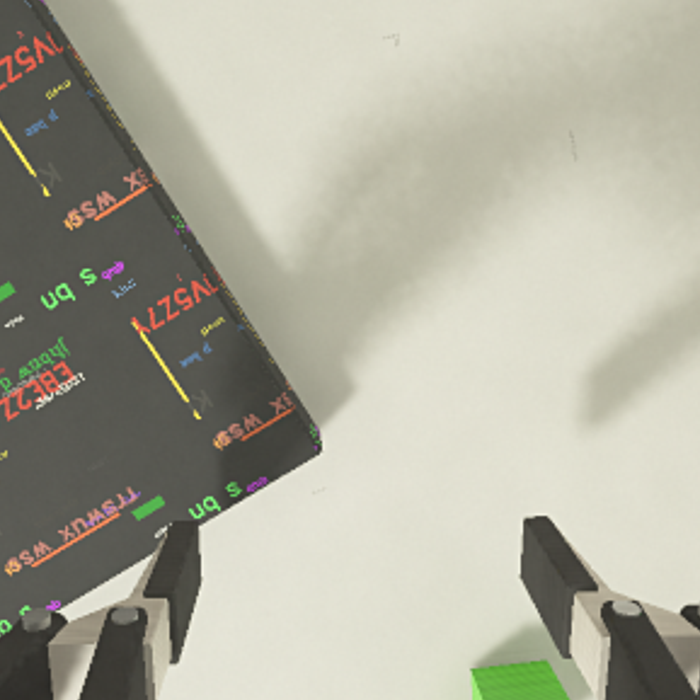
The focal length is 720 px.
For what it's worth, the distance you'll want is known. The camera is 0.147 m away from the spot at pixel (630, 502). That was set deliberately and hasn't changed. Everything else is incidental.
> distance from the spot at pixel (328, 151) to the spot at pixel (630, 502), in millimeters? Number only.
91
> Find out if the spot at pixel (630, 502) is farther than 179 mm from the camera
no
